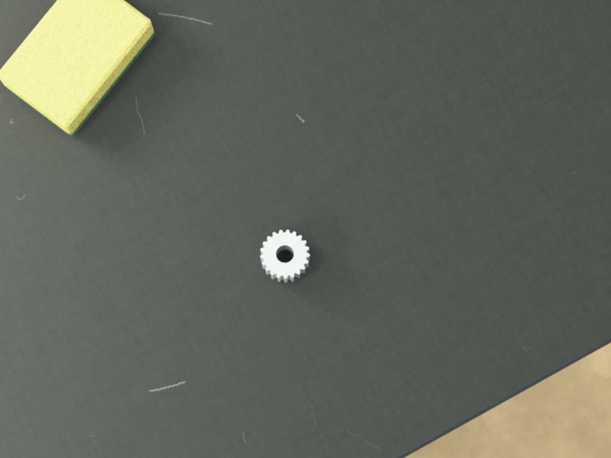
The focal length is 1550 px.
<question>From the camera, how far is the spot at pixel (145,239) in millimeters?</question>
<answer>~990 mm.</answer>
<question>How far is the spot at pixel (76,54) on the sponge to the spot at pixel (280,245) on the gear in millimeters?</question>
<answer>~177 mm.</answer>
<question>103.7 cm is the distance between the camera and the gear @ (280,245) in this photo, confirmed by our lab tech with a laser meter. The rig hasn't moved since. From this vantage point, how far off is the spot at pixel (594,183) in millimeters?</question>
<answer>~1066 mm.</answer>
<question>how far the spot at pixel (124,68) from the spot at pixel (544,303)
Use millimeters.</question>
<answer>~331 mm.</answer>
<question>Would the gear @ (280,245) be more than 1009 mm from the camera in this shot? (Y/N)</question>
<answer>Y.</answer>
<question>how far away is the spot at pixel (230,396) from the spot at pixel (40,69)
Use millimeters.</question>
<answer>~256 mm.</answer>
